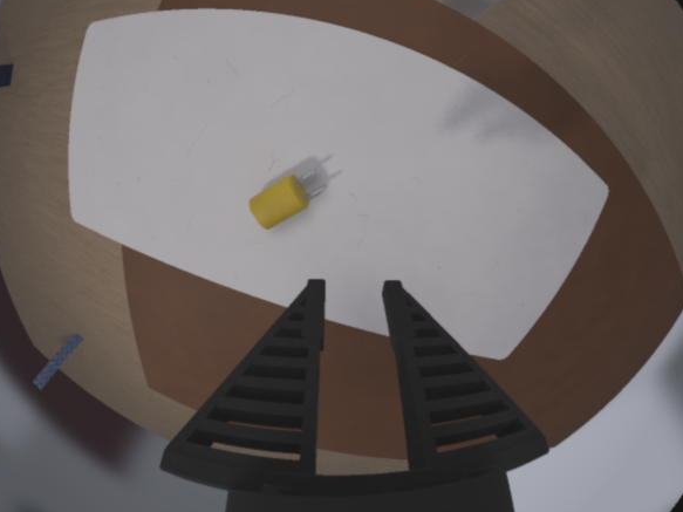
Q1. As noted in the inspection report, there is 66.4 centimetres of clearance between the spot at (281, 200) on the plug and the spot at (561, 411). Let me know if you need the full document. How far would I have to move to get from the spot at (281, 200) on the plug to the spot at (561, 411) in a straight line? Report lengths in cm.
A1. 66.4 centimetres

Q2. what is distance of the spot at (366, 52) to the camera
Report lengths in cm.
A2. About 14.1 centimetres

